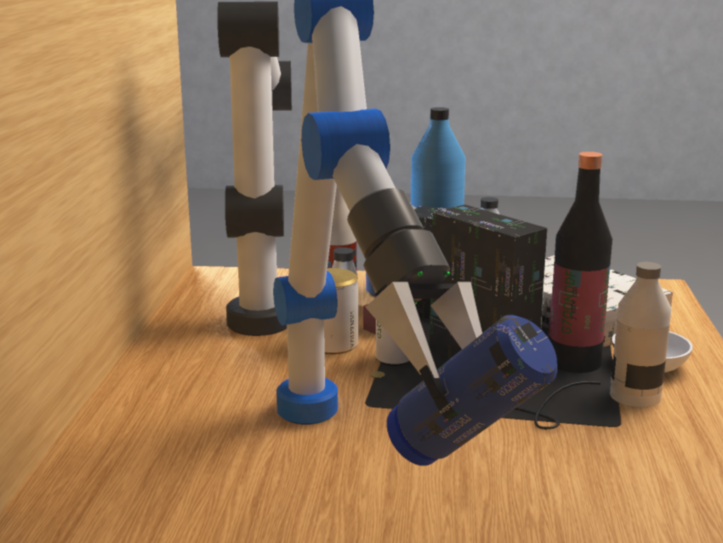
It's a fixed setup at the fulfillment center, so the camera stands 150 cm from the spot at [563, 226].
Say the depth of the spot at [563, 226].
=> It's 150 cm.
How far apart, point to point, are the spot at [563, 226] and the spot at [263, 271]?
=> Straight line: 51 cm.
